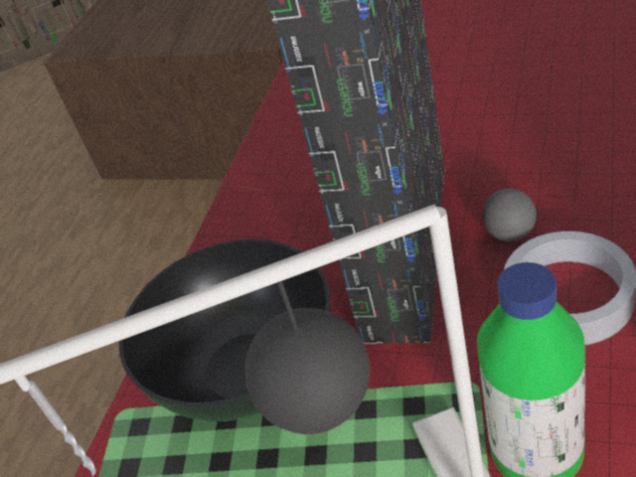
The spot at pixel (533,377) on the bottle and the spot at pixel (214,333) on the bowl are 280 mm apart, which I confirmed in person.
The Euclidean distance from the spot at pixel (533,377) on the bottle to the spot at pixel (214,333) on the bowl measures 280 mm.
